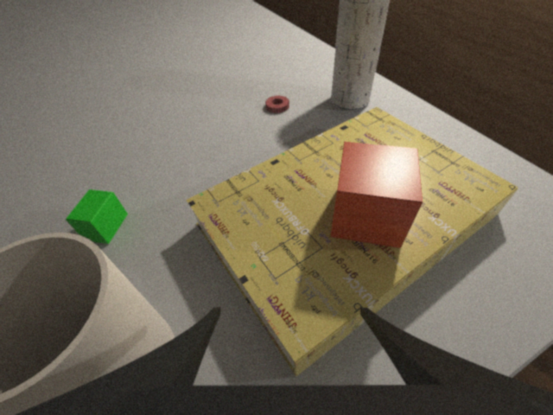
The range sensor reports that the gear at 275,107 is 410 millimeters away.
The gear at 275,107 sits 410 millimeters from the camera.
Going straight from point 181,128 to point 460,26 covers 603 millimeters.
